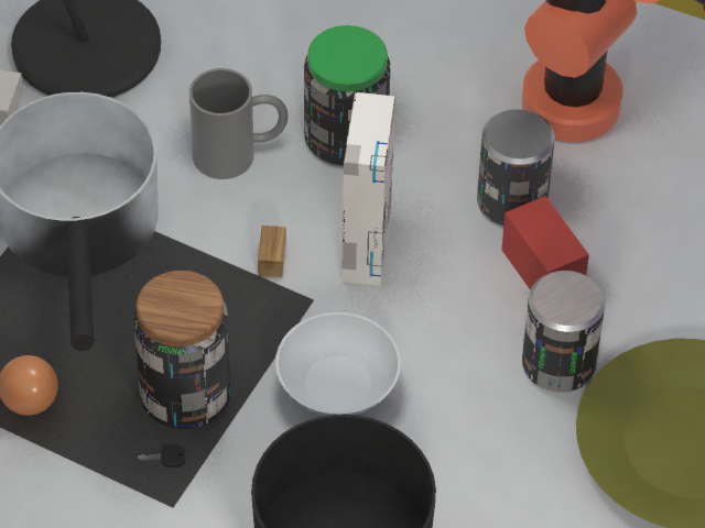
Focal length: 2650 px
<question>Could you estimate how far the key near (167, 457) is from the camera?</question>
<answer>2.56 m</answer>
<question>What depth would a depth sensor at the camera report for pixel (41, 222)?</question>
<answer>2.63 m</answer>
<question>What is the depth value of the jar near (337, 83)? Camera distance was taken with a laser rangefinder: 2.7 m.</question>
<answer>2.7 m</answer>
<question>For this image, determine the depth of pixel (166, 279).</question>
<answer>2.52 m</answer>
